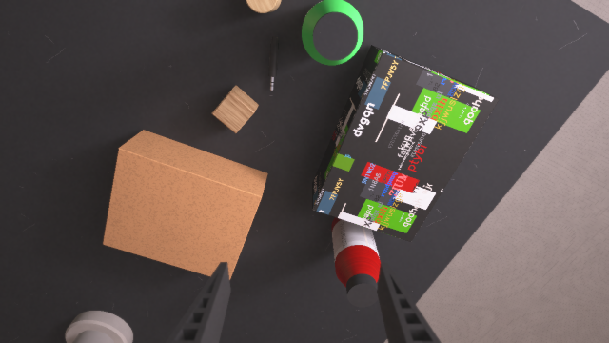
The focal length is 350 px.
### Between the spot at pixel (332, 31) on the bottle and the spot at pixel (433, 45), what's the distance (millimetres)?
~161 millimetres

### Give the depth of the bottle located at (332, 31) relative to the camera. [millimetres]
~228 millimetres

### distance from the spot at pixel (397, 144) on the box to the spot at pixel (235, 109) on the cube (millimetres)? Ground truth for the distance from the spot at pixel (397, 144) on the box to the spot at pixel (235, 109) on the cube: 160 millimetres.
160 millimetres

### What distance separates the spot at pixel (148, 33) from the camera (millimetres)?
~344 millimetres

